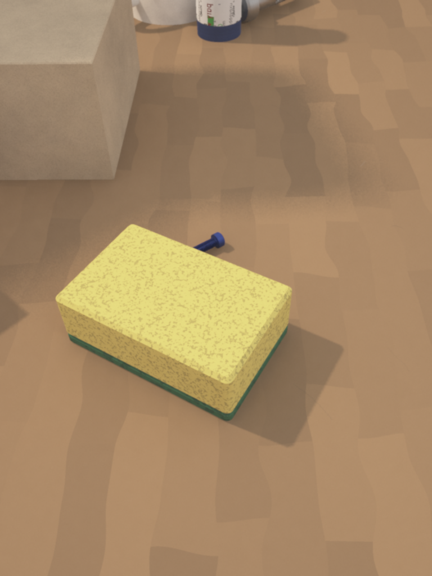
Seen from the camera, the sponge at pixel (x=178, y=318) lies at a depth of 10.3 inches.
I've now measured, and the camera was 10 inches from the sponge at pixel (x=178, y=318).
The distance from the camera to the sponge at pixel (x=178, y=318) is 10 inches.
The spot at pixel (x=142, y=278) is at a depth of 10.7 inches.
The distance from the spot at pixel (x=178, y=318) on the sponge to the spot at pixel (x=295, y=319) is 2.9 inches.
